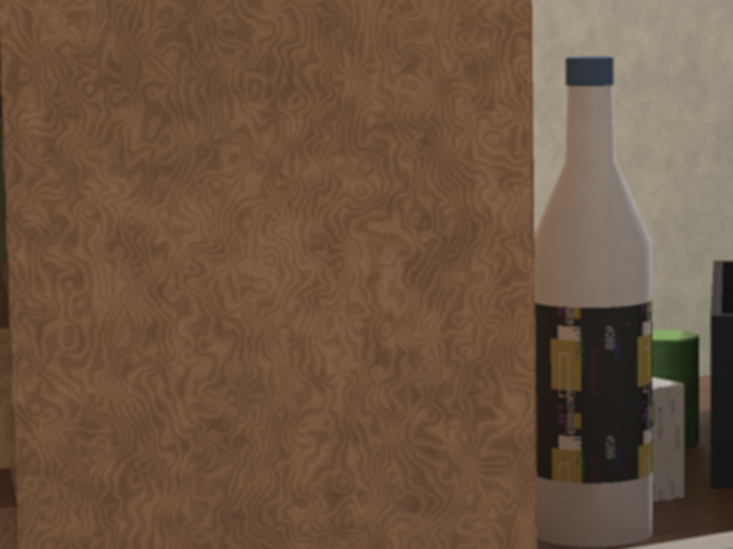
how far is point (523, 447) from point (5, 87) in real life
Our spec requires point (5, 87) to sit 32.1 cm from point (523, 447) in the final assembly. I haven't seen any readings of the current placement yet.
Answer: roughly 31 cm
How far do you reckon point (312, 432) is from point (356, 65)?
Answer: They're about 18 cm apart.
